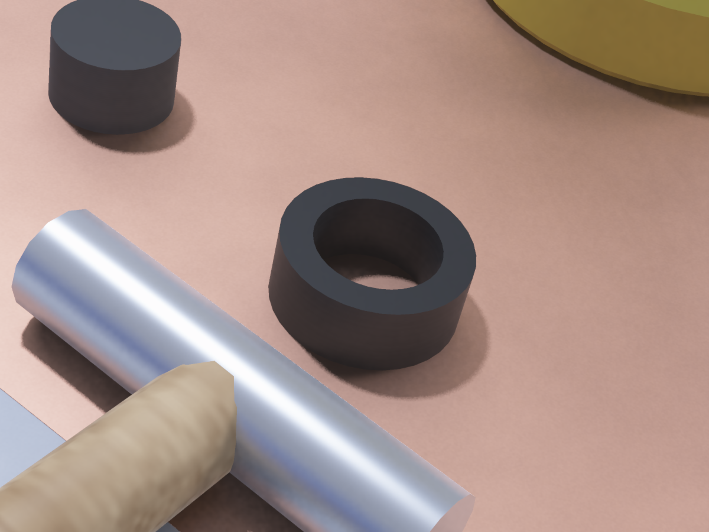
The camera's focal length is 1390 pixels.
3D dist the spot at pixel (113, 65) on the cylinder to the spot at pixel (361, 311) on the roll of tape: 4 inches
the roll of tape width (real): 1.8 inches
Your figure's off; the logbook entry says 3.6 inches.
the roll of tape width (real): 3.6 inches
